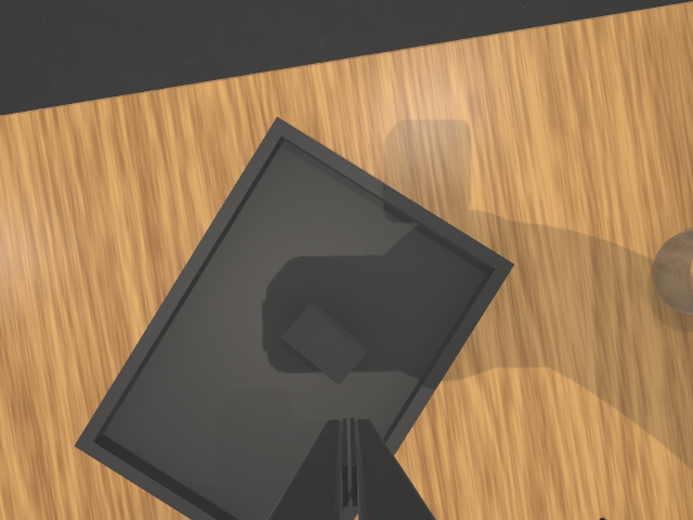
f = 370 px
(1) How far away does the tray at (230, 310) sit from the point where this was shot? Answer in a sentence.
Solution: Relative to the camera, the tray at (230, 310) sits at a depth of 203 millimetres.
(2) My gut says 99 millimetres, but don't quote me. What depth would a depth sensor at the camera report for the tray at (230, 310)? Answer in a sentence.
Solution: Measured from the camera, the tray at (230, 310) is 203 millimetres away.
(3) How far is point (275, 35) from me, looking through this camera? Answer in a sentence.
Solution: Along the camera's viewing axis, point (275, 35) is 1065 millimetres out.
